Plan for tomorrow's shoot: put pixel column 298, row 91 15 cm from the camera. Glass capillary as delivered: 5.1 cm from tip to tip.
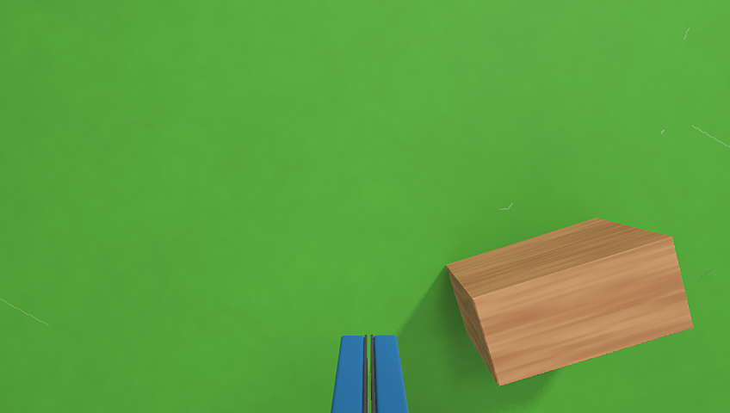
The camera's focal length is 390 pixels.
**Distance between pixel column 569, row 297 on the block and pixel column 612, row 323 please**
approximately 2.2 cm

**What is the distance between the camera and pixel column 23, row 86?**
approximately 20.3 cm

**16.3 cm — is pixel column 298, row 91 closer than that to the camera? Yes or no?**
no

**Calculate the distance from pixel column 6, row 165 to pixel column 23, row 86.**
approximately 4.4 cm

